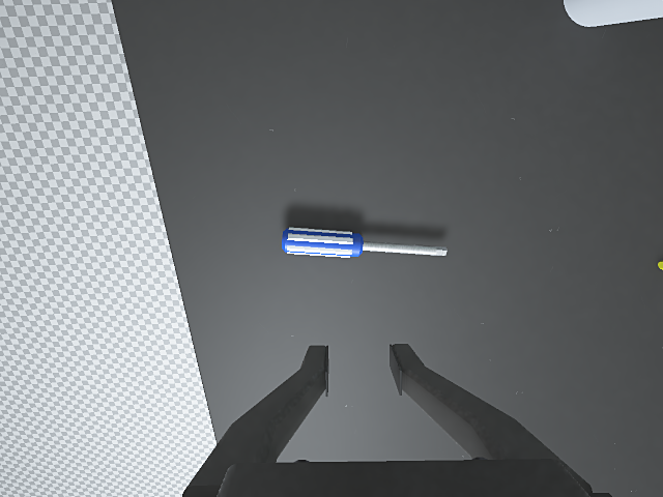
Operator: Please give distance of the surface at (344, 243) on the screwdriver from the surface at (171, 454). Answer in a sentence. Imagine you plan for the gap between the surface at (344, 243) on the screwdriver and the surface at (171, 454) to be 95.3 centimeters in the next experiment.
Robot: It's about 146.9 centimeters.
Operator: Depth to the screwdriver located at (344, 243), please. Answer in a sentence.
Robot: I'd say 27.8 centimeters.
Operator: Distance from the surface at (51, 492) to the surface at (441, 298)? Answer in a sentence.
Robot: The distance is about 188.8 centimeters.
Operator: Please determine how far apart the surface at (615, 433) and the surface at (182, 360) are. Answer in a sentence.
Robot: That's roughly 116.1 centimeters.
